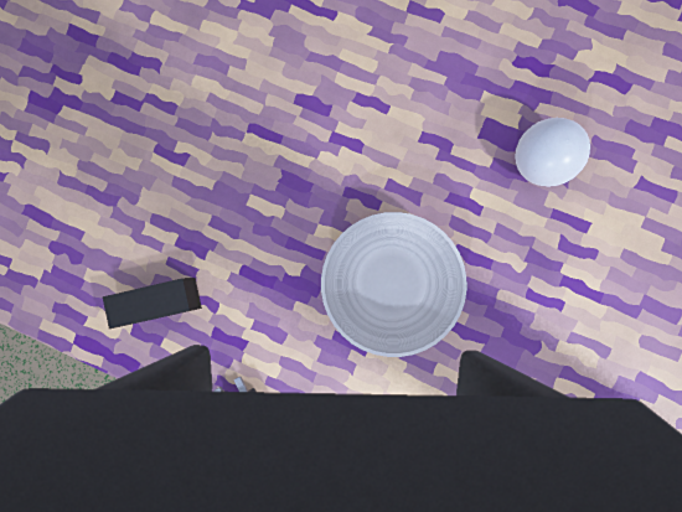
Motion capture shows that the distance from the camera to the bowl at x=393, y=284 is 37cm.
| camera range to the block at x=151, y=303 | 37cm |
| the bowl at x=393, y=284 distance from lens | 37cm |
